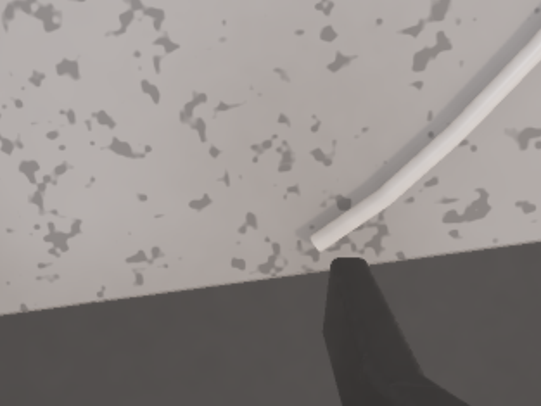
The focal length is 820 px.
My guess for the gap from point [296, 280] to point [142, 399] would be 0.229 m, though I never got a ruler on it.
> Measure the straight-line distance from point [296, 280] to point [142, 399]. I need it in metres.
0.298
